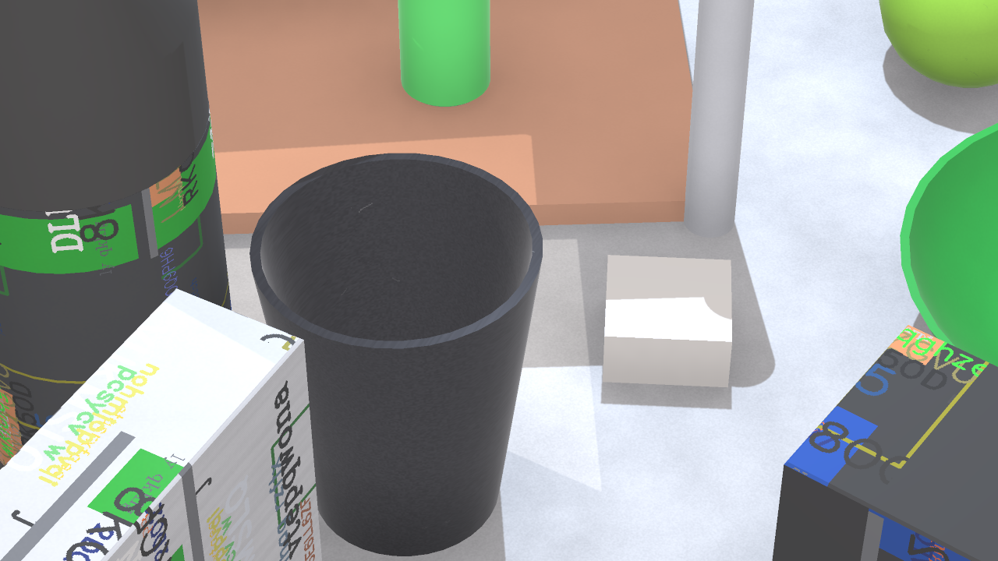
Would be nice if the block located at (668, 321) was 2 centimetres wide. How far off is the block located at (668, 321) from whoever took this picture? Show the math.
Actual size ≈ 4.1 cm
Opposite edges: (605, 318), (731, 323)
Size in pixels = √((731 - 605)² + (323 - 318)²) = 126 px
Focal length ≈ 2320 px
Distance = focal length × actual size / size in pixels = 2320 × 4.1 / 126 = 75.5 cm
